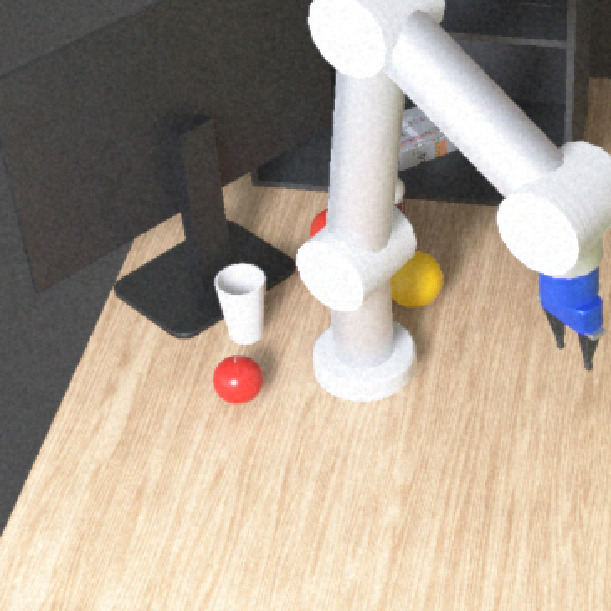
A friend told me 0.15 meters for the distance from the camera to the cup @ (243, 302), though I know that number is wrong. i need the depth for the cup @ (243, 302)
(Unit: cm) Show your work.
Actual size ≈ 10.5 cm
Opposite edges: (239, 265), (239, 342)
Apparent size = 342 - 265 = 77 px
Focal length ≈ 1680 px
Distance = focal length · actual size / apparent size = 1680 · 10.5 / 77 = 229.1 cm
